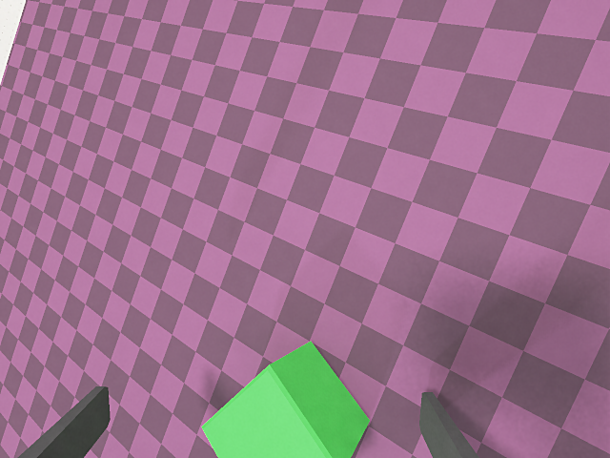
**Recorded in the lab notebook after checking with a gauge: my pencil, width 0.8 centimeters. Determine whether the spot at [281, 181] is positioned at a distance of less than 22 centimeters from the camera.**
yep

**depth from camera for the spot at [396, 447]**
About 11.6 centimeters from the camera.

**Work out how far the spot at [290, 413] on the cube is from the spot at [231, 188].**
It comes to 9.7 centimeters.

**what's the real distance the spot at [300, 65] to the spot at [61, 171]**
That's roughly 16.7 centimeters.

